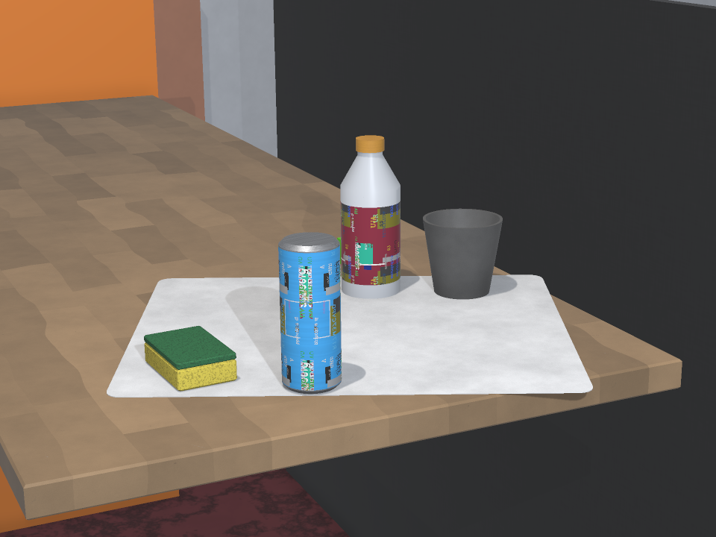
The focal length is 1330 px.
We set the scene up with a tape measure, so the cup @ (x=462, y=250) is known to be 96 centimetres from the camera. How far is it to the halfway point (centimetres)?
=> 48 centimetres
